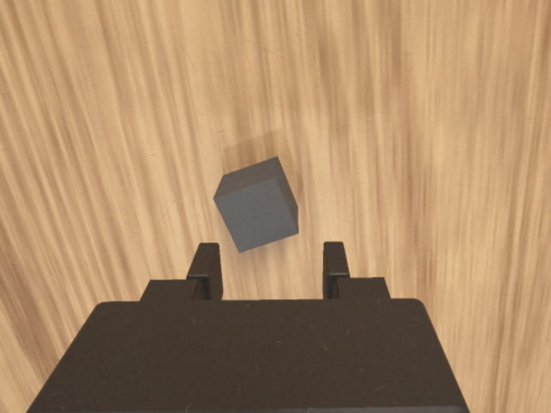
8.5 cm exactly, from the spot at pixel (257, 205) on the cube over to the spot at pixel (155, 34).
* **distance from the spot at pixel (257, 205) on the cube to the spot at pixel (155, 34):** 8.5 cm.
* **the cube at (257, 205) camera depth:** 19.3 cm.
